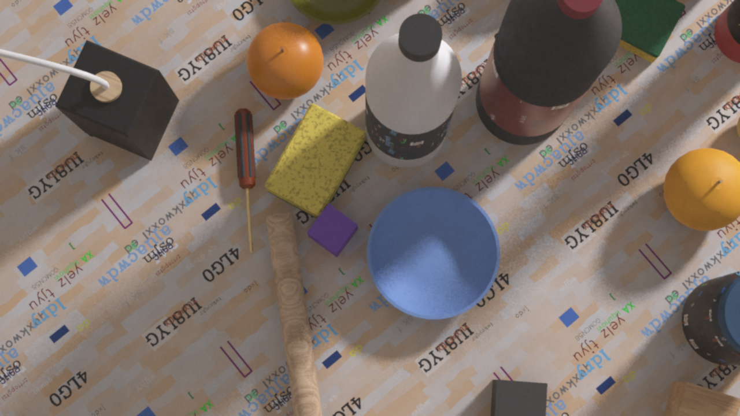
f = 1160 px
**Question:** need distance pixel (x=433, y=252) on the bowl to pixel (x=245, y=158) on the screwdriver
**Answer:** 0.194 m

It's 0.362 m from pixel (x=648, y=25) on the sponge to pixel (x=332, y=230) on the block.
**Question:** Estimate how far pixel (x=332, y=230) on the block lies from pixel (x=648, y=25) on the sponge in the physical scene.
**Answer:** 0.362 m

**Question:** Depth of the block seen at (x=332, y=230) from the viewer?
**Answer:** 1.074 m

